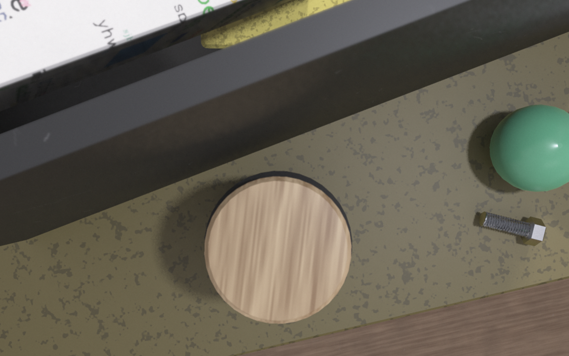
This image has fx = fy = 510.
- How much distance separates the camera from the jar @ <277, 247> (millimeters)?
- Approximately 225mm
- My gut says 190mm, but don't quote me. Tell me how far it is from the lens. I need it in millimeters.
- Approximately 225mm
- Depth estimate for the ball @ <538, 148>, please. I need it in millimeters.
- Approximately 286mm
